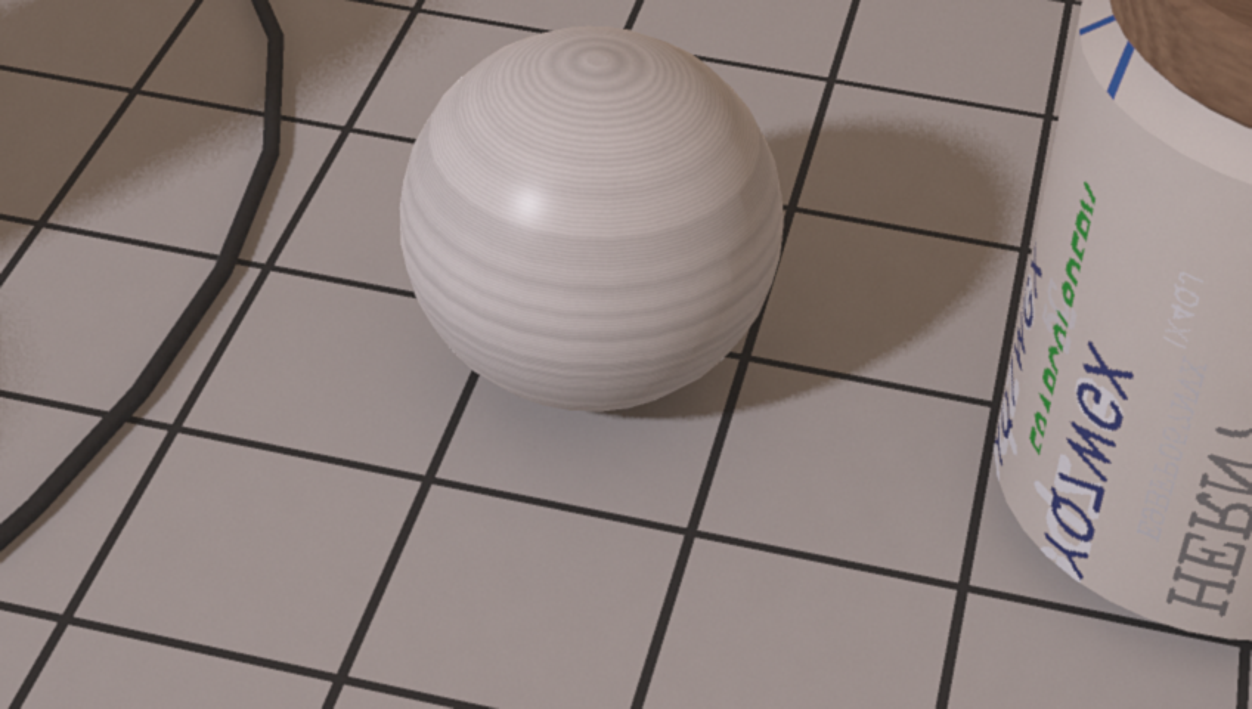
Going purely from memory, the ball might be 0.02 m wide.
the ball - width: 0.065 m.
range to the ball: 0.369 m.
